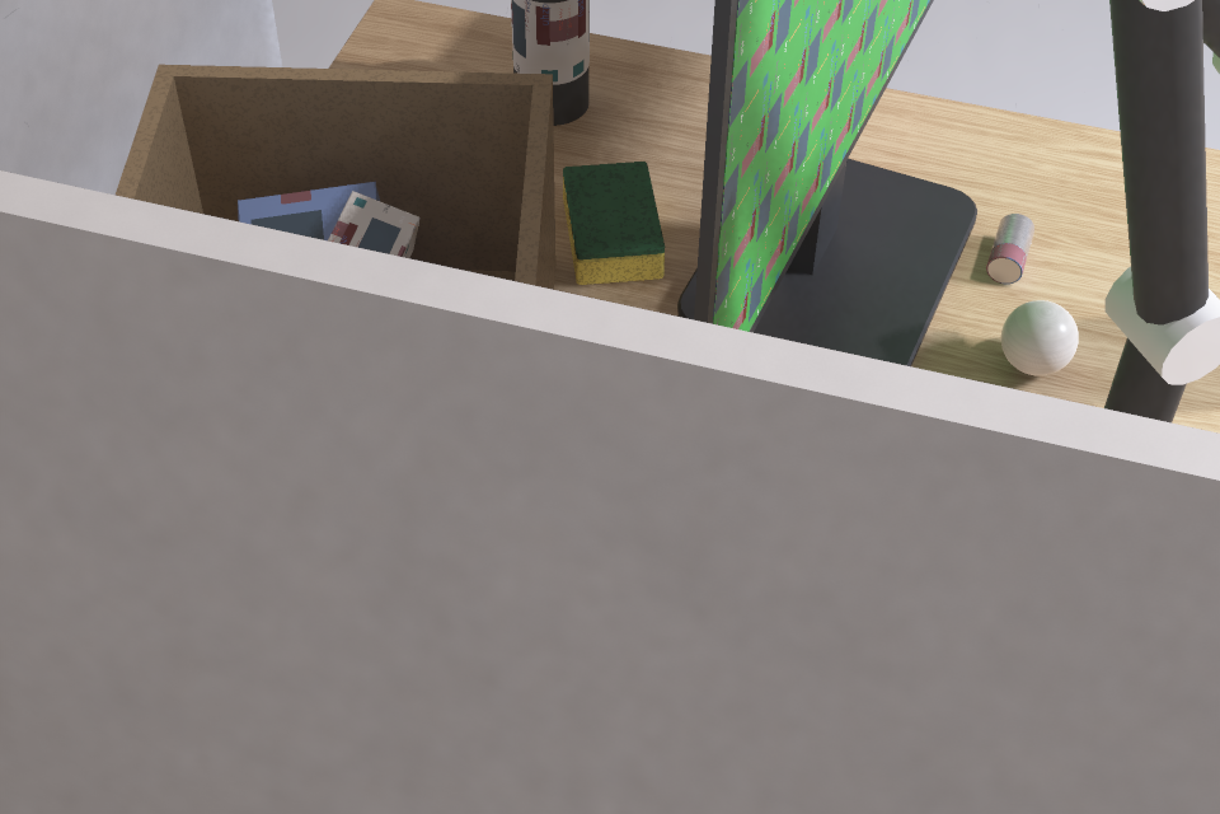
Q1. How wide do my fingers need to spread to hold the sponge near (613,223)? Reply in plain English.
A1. Measured across, the sponge near (613,223) comes to 2.6 in.

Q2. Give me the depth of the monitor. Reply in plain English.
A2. Along the camera's viewing axis, the monitor is 39.2 in out.

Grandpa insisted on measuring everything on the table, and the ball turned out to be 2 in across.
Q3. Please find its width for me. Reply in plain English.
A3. Measured across, the ball comes to 2 in.

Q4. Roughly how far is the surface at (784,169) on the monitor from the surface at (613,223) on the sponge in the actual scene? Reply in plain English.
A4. Between the surface at (784,169) on the monitor and the surface at (613,223) on the sponge, the distance is 10.5 in.

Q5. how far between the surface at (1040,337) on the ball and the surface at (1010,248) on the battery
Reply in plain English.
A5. Taking depth into account, the surface at (1040,337) on the ball and the surface at (1010,248) on the battery are 4.3 in apart.

